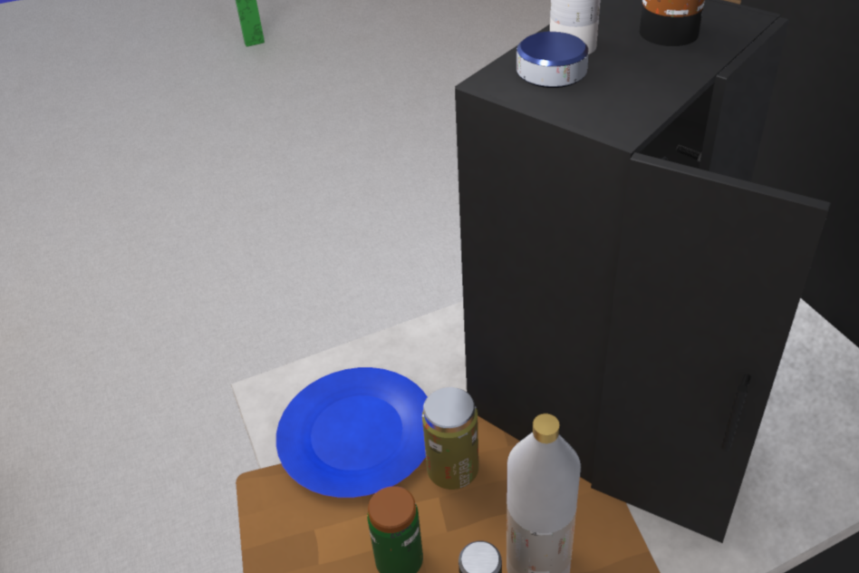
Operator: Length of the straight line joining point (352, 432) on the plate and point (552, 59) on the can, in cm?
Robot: 69.4
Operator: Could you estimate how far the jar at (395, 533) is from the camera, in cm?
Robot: 106.3
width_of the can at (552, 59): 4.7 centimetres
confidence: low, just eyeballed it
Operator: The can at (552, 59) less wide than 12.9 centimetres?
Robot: yes
